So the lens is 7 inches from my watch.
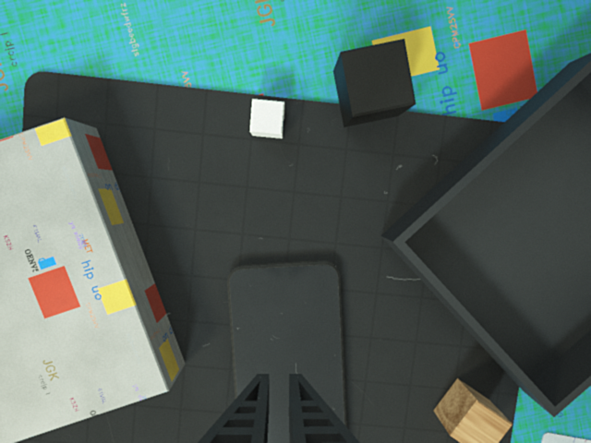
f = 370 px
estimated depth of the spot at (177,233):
9.8 inches
